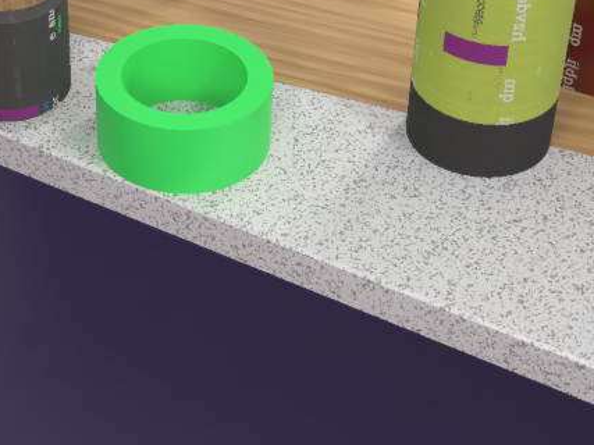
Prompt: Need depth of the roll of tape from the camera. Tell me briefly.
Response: The depth of the roll of tape is 39.4 inches.

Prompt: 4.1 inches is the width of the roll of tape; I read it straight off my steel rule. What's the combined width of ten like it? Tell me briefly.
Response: Going by the figure you gave, it's 41 inches.

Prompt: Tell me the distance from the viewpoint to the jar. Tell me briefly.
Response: The camera is separated from the jar by 41 inches.

